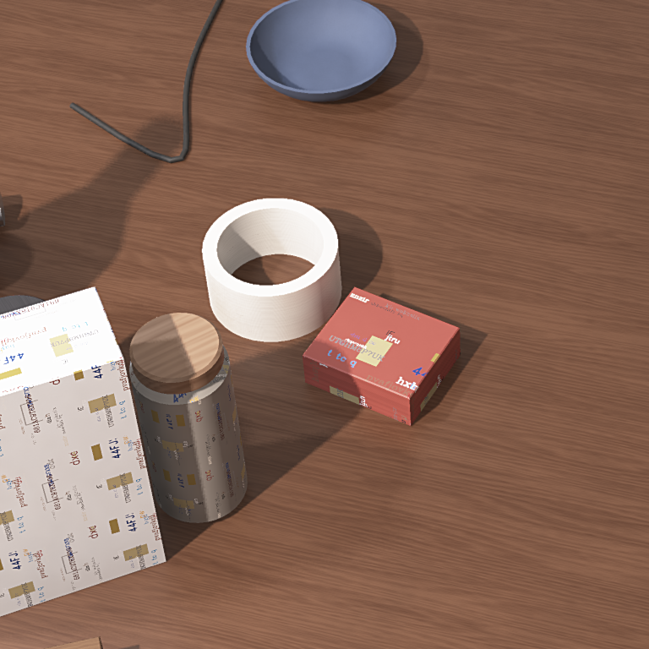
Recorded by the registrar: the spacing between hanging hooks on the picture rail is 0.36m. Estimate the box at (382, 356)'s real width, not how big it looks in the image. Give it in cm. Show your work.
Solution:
Depth ≈ 144.5 cm
Opposite edges: (322, 330), (442, 380)
Size in the image = sqrt((442 - 322)^2 + (380 - 330)^2) = 130 px
Focal length ≈ 2090 px
Actual size = depth * size in the image / focal length = 144.5 * 130 / 2090 = 9.0 cm
